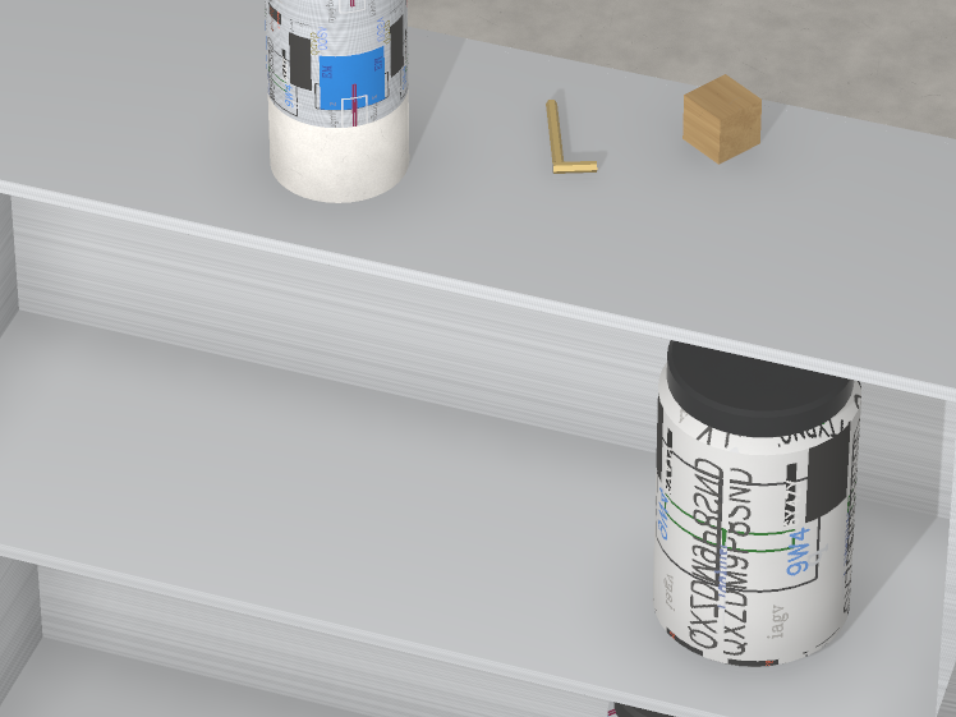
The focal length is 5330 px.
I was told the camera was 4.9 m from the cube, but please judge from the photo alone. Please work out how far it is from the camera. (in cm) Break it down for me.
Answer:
True size: about 3.9 cm
Opposite edges: (683, 138), (760, 99)
Size in pixels = sqrt((760 - 683)^2 + (138 - 99)^2) = 86 px
Depth = focal length * true size / size in pixels = 5330 * 3.9 / 86 = 241.7 cm
